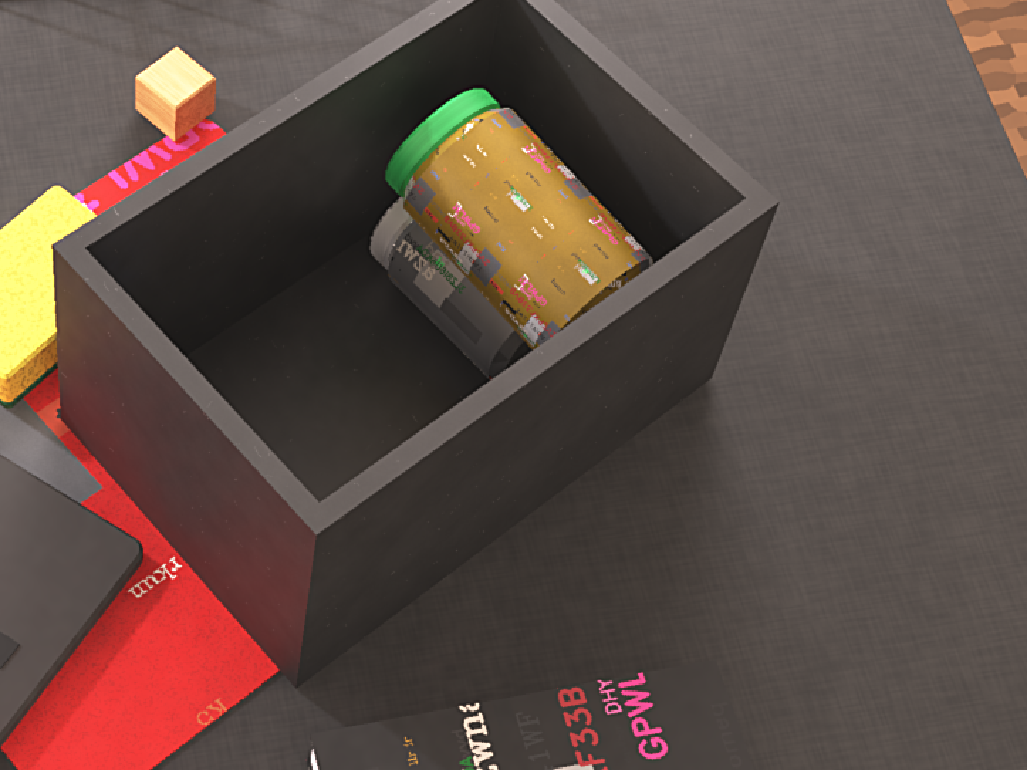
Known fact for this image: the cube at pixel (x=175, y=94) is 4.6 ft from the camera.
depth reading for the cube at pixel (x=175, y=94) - 4.6 ft
